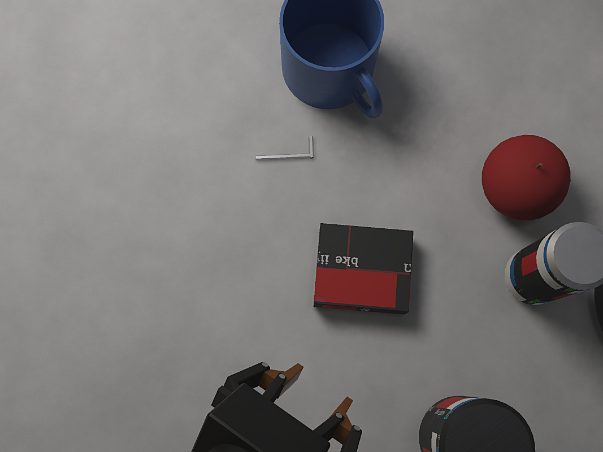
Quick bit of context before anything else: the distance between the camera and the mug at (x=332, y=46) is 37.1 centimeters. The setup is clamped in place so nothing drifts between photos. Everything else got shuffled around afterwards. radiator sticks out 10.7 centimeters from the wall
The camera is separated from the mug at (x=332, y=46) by 37.1 centimeters.
